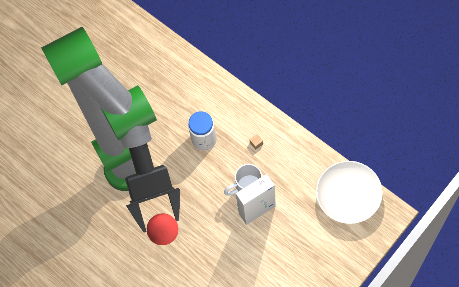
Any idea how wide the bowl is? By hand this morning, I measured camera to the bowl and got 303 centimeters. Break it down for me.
Depth ≈ 303.0 cm (given)
Edges: (316, 192), (382, 192)
Size in pixels = 382 - 316 = 66 px
Focal length ≈ 1000 px
Real size = depth × size in pixels / focal length = 303.0 × 66 / 1000 = 20.0 cm
